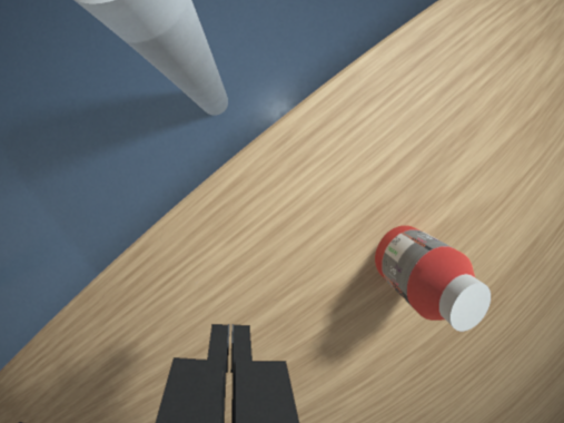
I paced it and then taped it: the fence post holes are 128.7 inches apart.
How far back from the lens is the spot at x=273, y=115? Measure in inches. 41
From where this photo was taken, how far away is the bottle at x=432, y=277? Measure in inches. 6.9
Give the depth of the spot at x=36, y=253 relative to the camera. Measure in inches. 40.6
